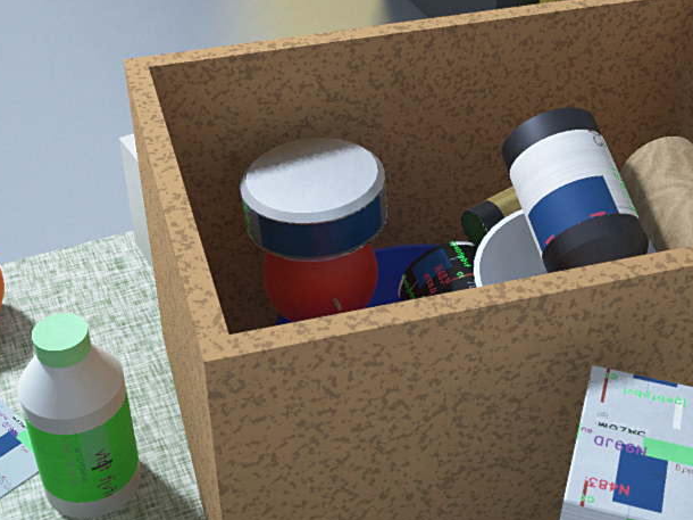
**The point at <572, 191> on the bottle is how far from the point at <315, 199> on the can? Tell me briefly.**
14.4 cm or so.

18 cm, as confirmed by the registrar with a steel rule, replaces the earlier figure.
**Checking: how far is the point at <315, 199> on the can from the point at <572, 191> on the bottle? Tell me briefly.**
18 cm

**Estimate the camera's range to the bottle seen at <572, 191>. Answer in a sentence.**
The depth is 69.7 cm.

